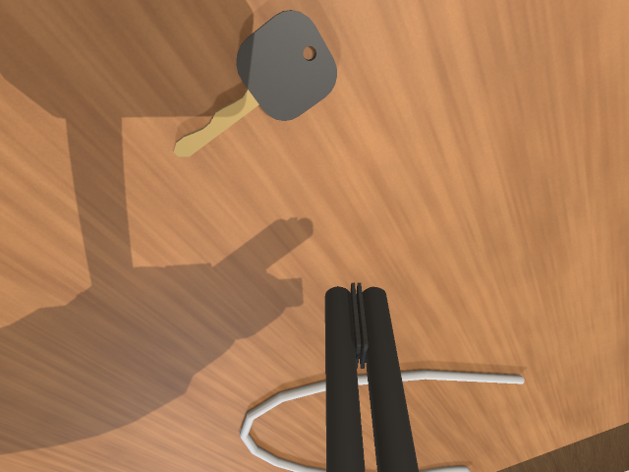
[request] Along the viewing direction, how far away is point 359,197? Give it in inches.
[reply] About 5.5 inches.
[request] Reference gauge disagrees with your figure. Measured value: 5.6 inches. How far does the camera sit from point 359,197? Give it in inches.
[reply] 5.6 inches.
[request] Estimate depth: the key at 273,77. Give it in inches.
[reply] About 4.3 inches.
